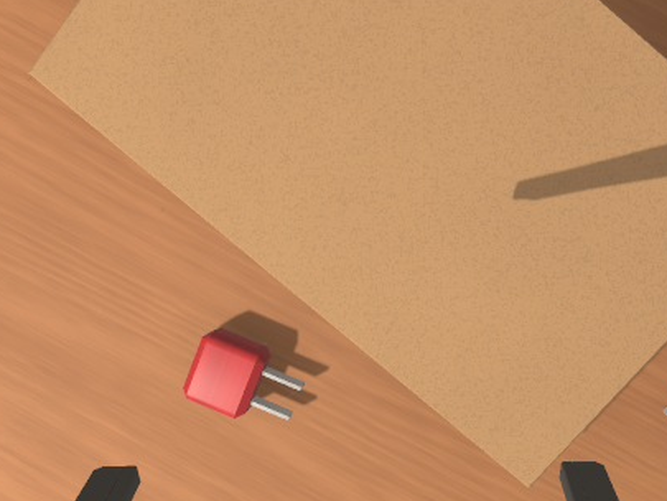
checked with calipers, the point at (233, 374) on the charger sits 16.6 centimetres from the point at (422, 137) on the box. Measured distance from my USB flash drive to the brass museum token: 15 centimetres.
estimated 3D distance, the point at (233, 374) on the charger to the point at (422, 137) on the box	16.6 centimetres
